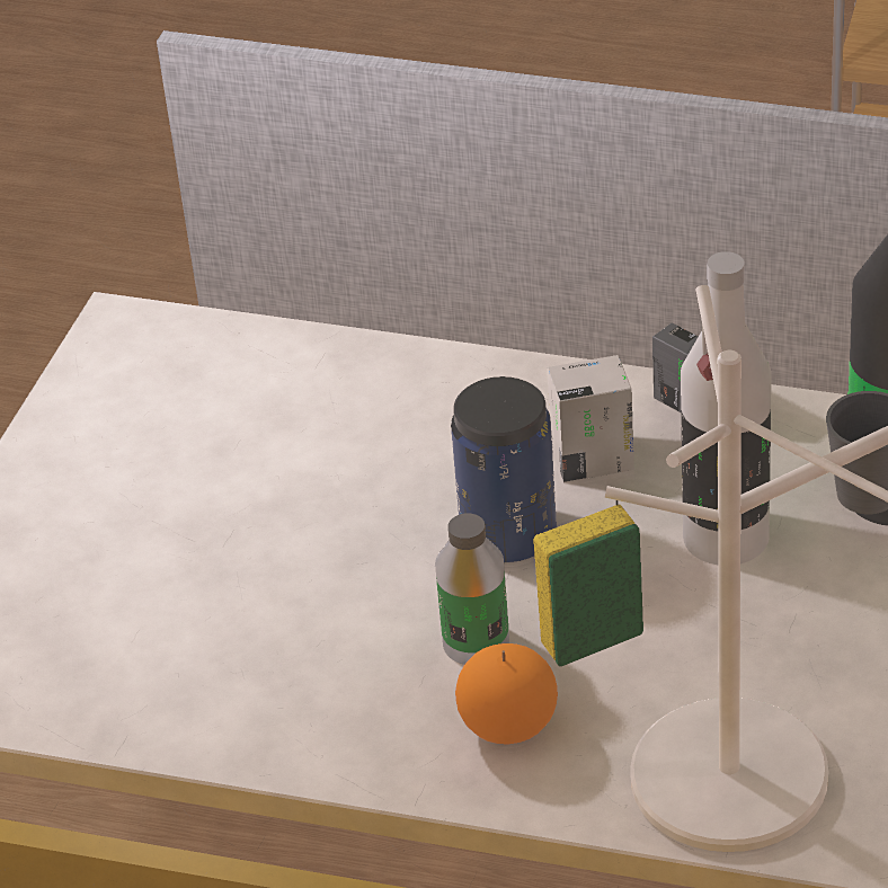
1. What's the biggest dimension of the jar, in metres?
0.16 metres
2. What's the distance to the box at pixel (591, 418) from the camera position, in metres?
2.44 metres
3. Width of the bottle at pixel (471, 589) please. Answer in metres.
0.06 metres
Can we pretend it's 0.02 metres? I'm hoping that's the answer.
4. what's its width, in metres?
0.06 metres
